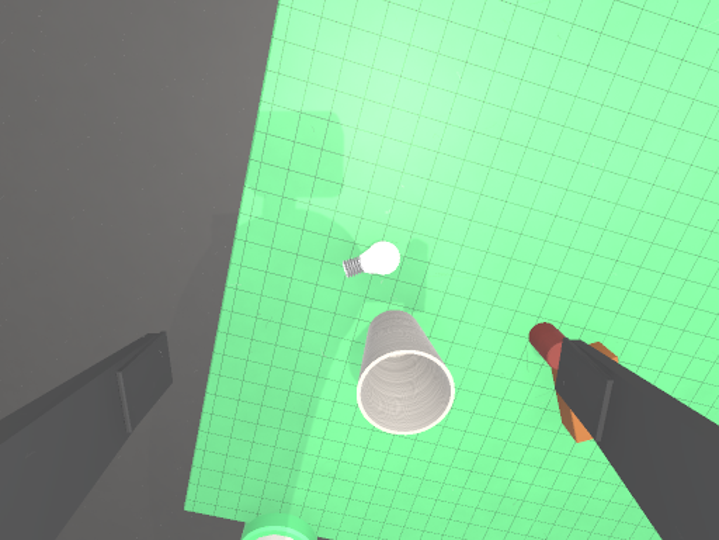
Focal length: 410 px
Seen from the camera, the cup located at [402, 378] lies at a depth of 38 centimeters.
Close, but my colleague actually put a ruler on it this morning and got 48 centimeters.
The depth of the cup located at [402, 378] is 48 centimeters.
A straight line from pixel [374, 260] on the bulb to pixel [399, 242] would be 5 centimeters long.
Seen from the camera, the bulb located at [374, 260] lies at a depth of 45 centimeters.
